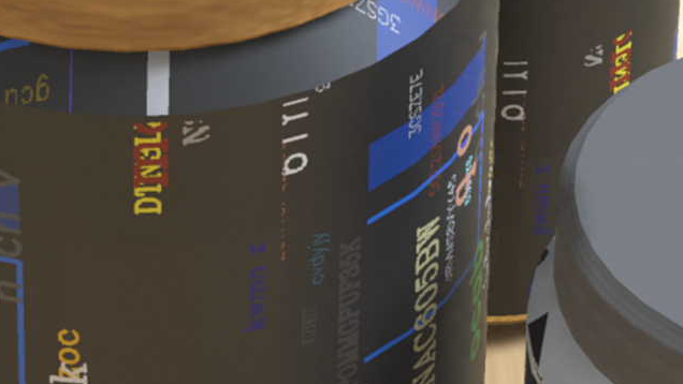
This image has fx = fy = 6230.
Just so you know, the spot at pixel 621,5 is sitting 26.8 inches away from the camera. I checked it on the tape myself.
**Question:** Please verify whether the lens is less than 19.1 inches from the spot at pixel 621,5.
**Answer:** No.

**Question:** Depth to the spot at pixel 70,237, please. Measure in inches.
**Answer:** Around 22.8 inches.

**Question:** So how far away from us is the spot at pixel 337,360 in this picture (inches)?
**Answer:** Around 23.5 inches.

